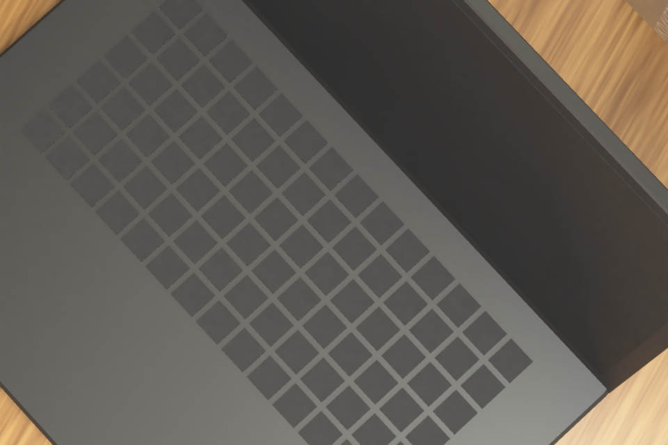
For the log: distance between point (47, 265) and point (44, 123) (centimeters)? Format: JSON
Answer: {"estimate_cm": 7.3}
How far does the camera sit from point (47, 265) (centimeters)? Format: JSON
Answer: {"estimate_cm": 116.7}
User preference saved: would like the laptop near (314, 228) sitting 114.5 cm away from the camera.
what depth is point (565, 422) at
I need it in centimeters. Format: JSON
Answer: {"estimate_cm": 115.6}
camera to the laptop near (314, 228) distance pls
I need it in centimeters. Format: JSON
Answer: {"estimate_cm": 116.9}
